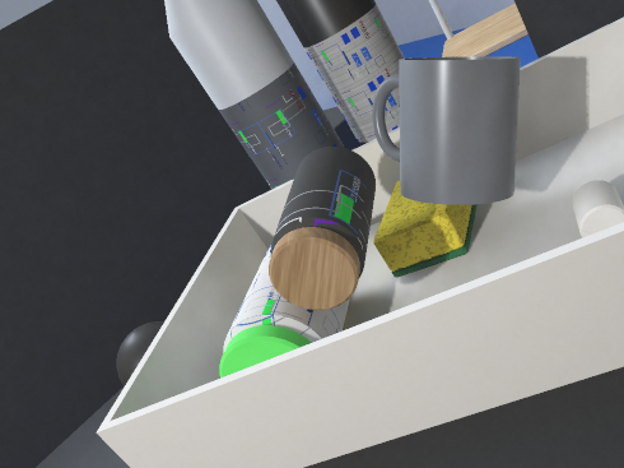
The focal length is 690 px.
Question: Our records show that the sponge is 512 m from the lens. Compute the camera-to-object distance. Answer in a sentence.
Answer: I think there's been a mix-up: it looks like 512 mm, not 512 m.

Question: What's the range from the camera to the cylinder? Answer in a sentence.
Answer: That's 417 mm.

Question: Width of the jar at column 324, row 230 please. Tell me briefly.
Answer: Something like 58 mm.

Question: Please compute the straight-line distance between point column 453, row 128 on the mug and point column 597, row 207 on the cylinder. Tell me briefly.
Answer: About 105 mm.

